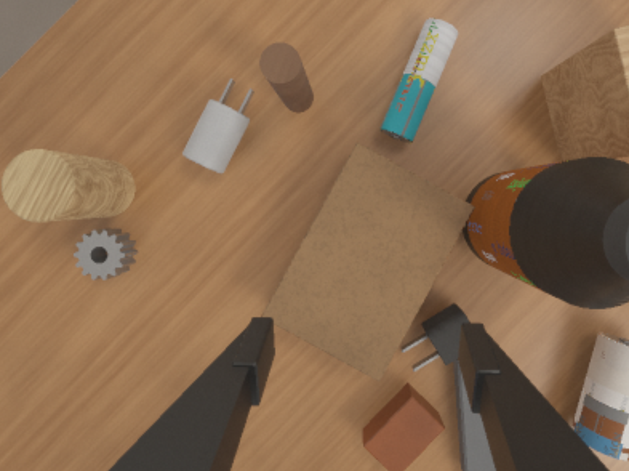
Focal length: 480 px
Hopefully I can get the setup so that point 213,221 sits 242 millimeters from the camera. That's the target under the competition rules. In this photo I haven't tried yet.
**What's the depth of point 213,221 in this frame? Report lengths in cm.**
29.8 centimeters

